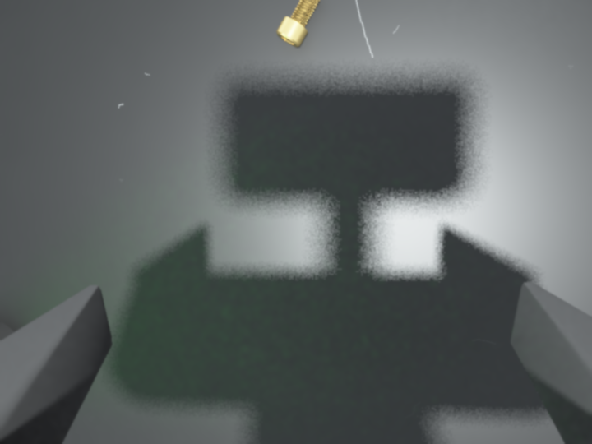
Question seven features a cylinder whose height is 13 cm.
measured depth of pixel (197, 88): 37 cm.
